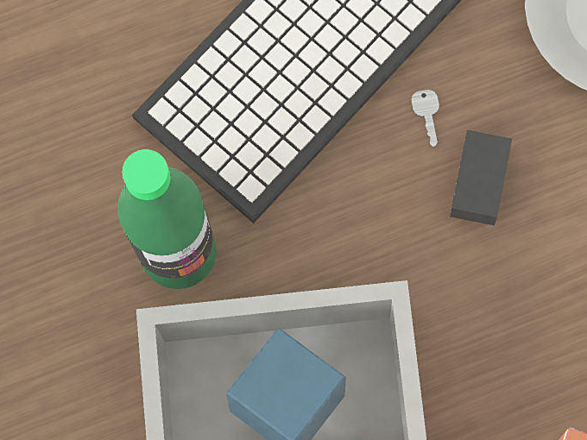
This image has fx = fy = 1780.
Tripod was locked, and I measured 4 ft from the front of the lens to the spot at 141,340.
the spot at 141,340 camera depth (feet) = 4
